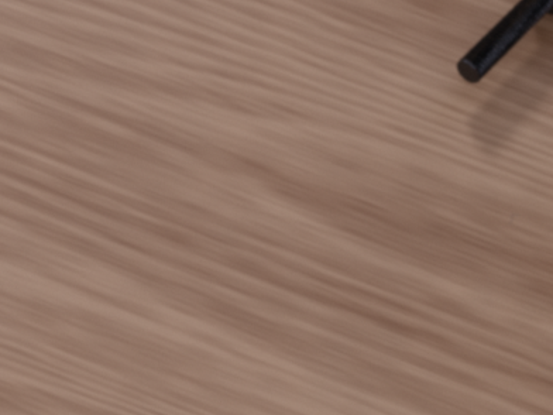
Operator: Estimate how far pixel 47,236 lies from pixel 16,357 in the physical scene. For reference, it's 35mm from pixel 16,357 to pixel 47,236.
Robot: 35mm
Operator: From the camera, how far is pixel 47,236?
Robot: 625mm
